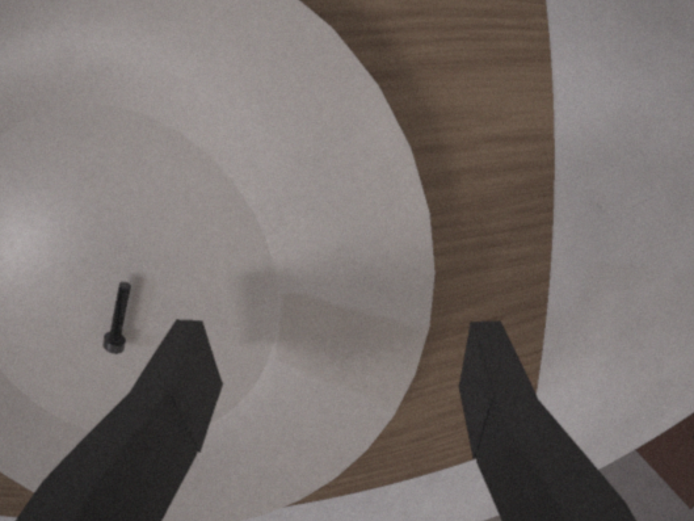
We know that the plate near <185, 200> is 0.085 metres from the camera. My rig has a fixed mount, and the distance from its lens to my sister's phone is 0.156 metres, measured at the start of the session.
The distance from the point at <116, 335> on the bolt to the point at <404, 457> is 0.098 metres.
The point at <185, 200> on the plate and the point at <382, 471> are 0.108 metres apart.
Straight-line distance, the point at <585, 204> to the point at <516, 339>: 0.046 metres.
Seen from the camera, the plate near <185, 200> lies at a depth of 0.085 metres.
